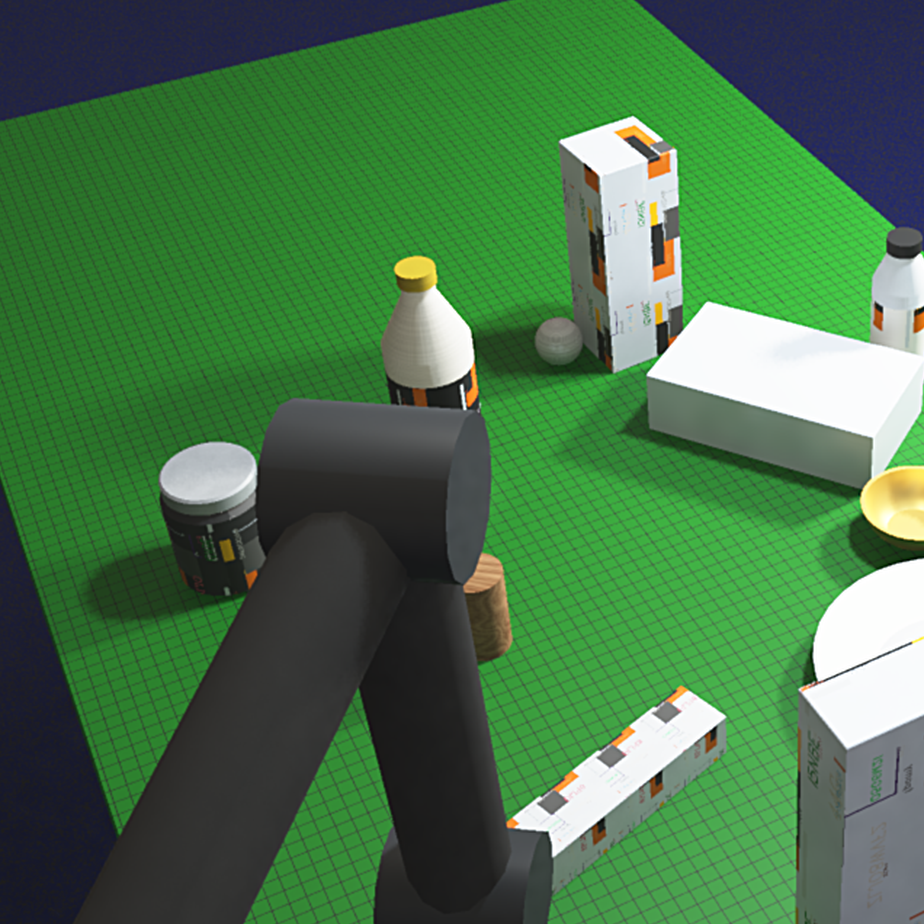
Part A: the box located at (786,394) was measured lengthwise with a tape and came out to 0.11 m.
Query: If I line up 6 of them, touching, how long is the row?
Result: 0.66 m
